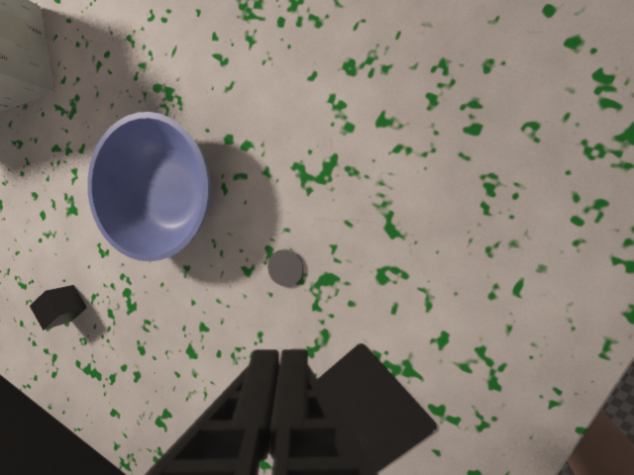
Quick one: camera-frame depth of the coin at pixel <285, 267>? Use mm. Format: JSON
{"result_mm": 181}
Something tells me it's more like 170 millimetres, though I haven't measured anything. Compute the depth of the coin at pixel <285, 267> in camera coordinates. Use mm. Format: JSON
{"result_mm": 181}
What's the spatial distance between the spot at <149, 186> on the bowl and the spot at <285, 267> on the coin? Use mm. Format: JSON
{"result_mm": 95}
